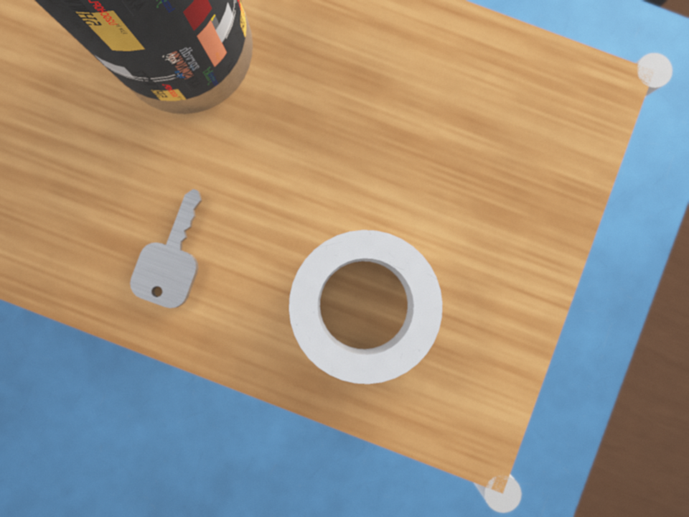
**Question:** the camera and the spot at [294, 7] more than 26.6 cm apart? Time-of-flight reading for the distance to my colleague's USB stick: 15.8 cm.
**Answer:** no

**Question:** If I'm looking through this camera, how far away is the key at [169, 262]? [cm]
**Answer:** About 20.7 cm.

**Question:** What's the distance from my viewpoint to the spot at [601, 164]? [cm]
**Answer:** Its depth is about 21.3 cm.

